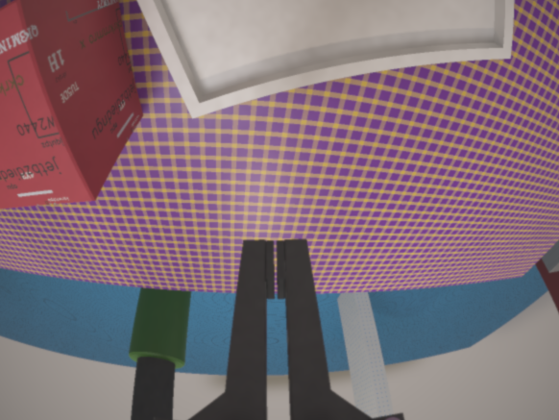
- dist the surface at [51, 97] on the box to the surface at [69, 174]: 2.7 cm
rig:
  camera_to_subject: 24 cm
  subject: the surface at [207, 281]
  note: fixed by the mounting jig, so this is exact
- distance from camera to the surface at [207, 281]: 24 cm
